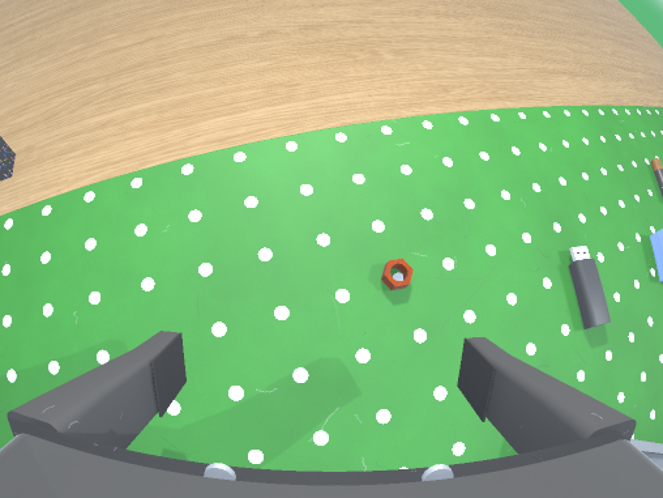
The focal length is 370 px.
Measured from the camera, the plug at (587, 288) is 0.179 m away.
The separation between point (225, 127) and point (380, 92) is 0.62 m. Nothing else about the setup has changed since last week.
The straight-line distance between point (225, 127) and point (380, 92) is 0.62 m.
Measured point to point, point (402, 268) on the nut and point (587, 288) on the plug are 0.115 m apart.
